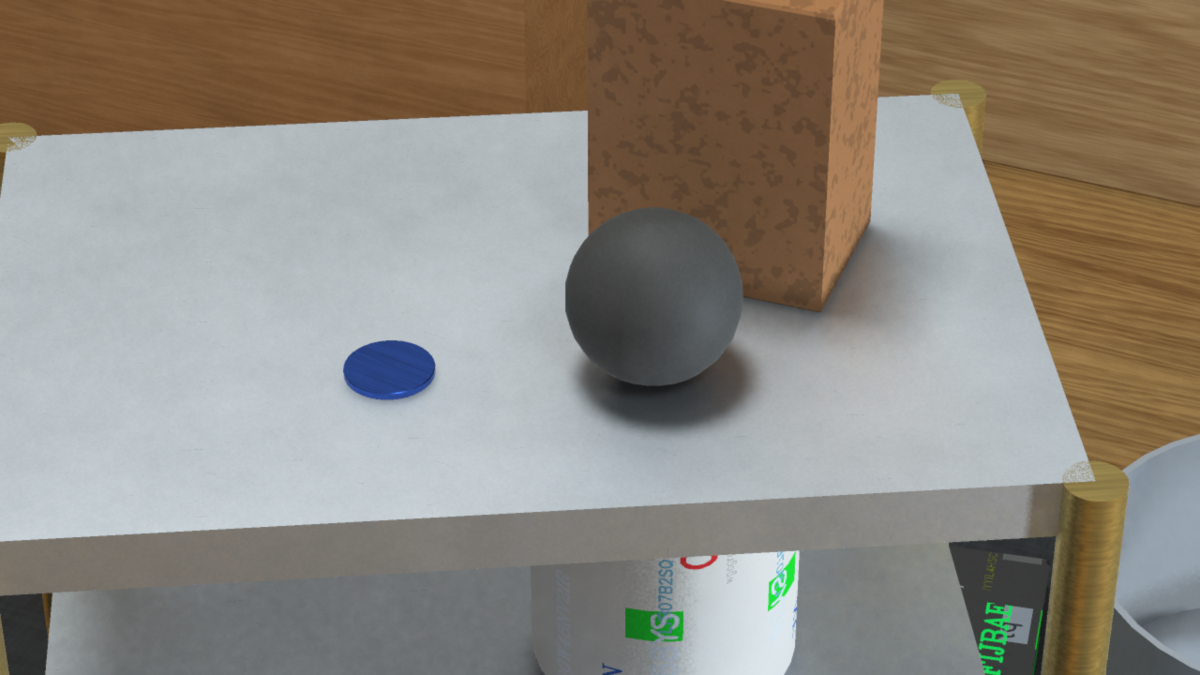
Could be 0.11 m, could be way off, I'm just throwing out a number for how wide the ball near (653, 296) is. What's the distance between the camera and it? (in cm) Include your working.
True size: about 4.2 cm
Edge pixels: (565, 296), (742, 296)
Apparent size = 742 - 565 = 177 px
Focal length: about 3080 px
Depth = focal length * true size / apparent size = 3080 * 4.2 / 177 = 73.1 cm
